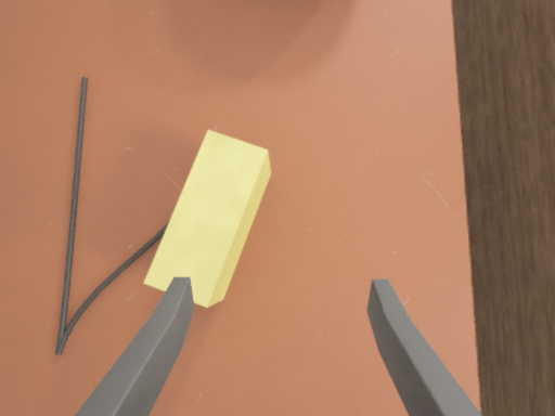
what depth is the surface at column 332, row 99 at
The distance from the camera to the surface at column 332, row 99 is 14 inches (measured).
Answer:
14 inches
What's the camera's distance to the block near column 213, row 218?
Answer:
11 inches
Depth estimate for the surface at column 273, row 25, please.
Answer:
15 inches
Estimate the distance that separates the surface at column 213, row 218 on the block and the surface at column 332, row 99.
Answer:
7 inches
